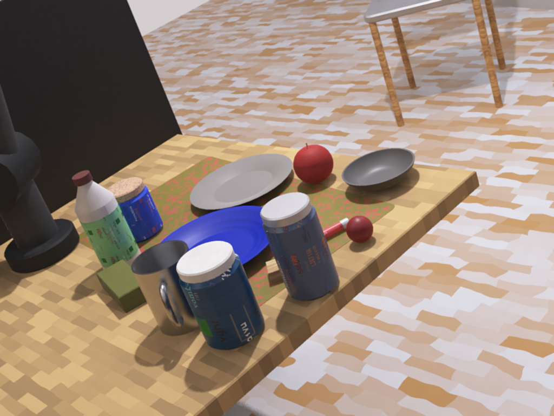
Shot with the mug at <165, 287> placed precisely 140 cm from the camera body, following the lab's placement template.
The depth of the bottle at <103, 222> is 170.7 cm.
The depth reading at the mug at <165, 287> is 140 cm.
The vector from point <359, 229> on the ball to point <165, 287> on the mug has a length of 36.9 cm.
